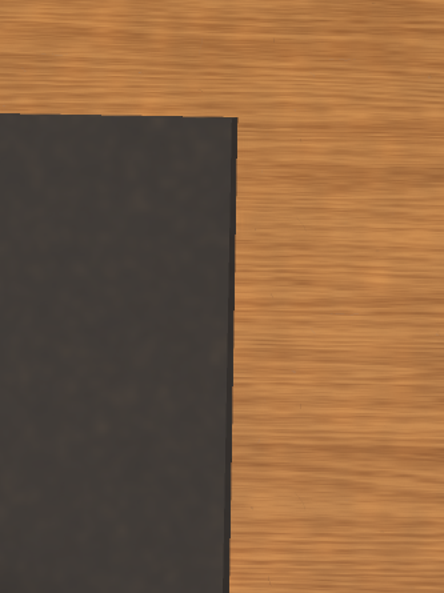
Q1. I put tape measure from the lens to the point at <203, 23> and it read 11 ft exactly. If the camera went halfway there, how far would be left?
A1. 5.5 ft

